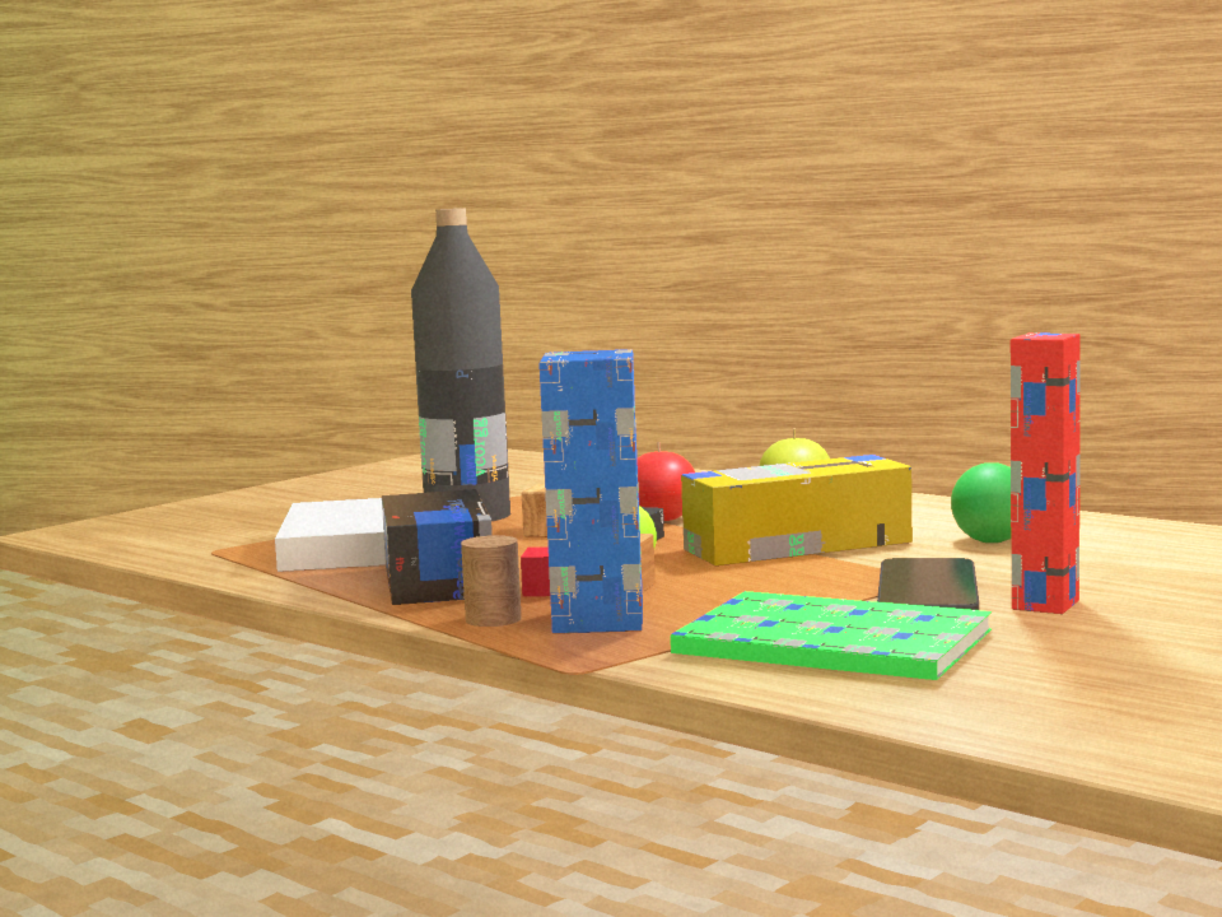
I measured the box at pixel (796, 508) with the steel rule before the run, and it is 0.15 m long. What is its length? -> 0.15 m
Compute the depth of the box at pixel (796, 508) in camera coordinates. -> 1.11 m
